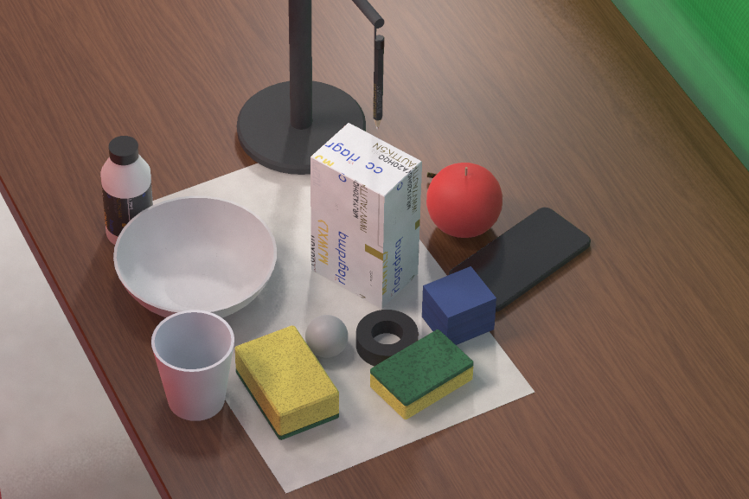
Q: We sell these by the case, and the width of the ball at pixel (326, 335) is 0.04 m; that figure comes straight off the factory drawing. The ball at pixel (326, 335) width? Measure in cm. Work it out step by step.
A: True size ≈ 4.0 cm (from the question)
There's nothing to calculate: the width is 4.0 cm.
